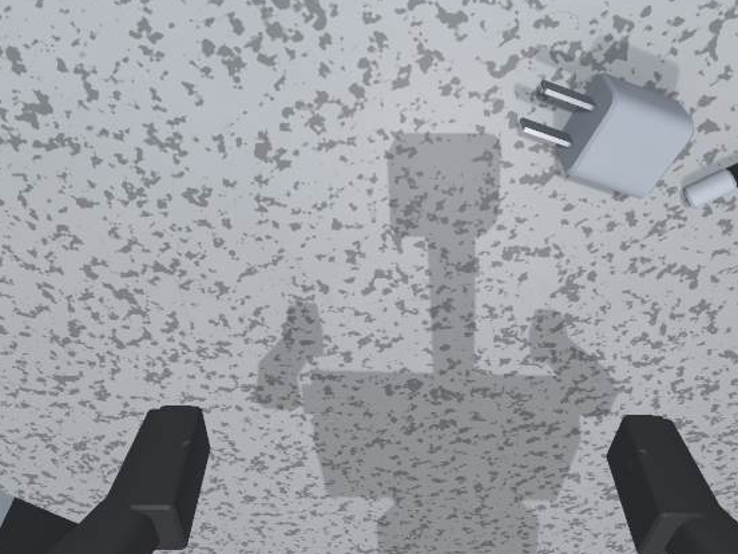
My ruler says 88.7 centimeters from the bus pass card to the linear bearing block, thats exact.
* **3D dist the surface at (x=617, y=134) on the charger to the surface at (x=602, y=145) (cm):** 0.5
